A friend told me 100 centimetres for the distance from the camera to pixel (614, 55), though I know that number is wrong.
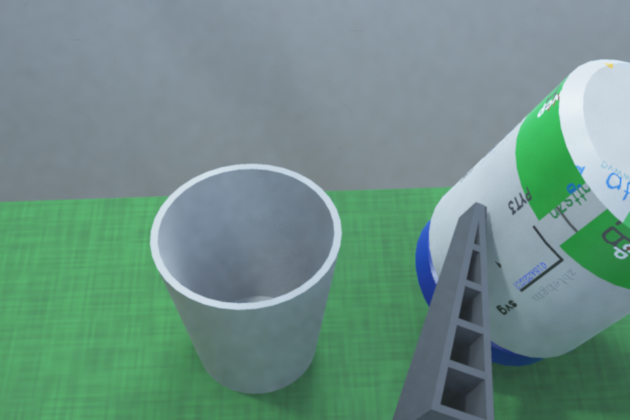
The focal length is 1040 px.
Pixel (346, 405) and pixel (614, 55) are 46.5 centimetres apart.
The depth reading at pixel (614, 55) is 82.4 centimetres.
